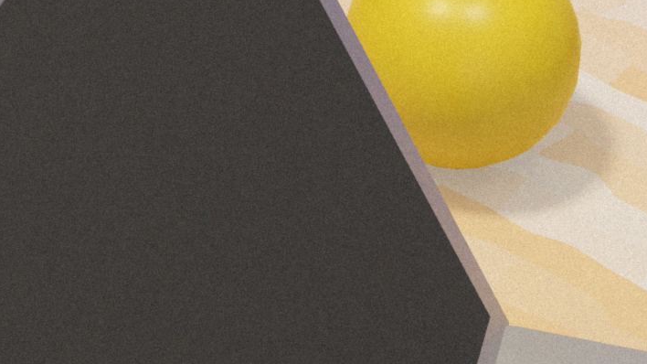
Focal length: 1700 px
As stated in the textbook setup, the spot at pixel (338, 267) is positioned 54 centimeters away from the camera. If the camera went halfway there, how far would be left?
27 centimeters
